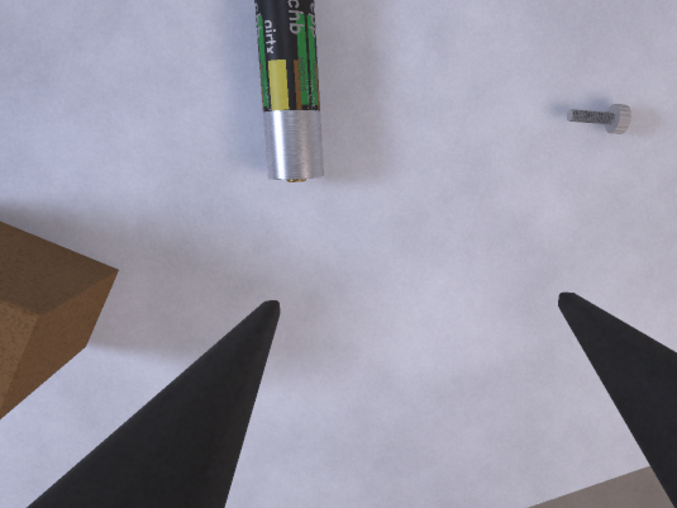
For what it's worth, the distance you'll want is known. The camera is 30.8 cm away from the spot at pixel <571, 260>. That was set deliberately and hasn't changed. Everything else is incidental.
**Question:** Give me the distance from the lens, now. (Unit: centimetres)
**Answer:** 30.8 cm

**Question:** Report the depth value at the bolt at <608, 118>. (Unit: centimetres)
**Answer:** 28.3 cm

